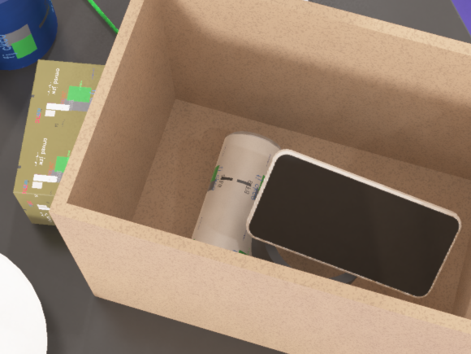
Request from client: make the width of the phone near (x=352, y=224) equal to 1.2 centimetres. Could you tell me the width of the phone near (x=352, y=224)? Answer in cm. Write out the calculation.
Depth ≈ 83.6 cm
Edge pixels: (337, 268), (370, 180)
Size in pixels = √((370 − 337)² + (268 − 180)²) = 94 px
Focal length ≈ 1100 px
Real size = depth × size in pixels / focal length = 83.6 × 94 / 1100 = 7.1 cm
